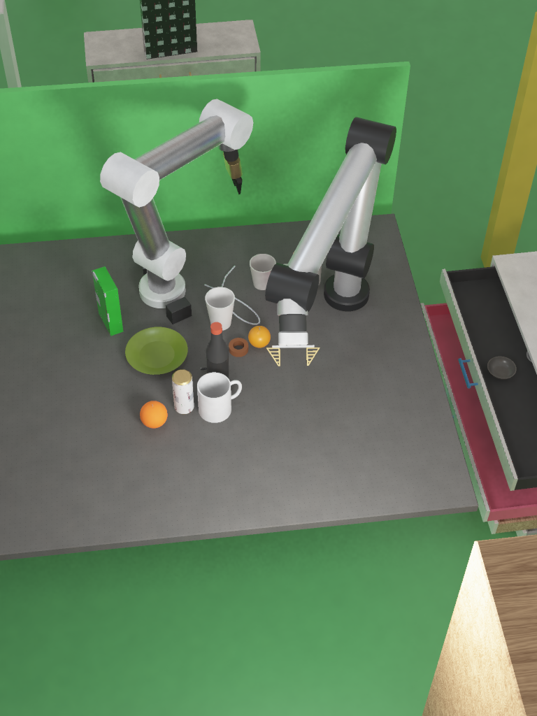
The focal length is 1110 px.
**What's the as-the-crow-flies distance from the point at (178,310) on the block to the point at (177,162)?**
about 0.45 meters

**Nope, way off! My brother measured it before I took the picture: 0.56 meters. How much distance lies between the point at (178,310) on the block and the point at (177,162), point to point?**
0.56 meters

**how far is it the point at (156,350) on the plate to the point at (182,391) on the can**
about 0.32 meters

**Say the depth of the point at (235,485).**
about 3.52 meters

